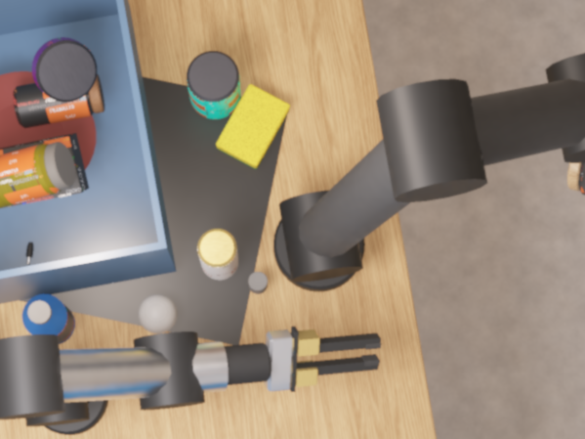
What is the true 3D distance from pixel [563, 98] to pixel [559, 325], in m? 1.33 m.
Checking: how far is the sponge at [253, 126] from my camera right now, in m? 2.25 m.
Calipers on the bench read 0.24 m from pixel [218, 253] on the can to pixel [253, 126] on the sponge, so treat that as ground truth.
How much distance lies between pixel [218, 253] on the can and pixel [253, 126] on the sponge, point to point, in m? 0.24 m.
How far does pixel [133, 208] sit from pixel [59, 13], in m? 0.31 m.
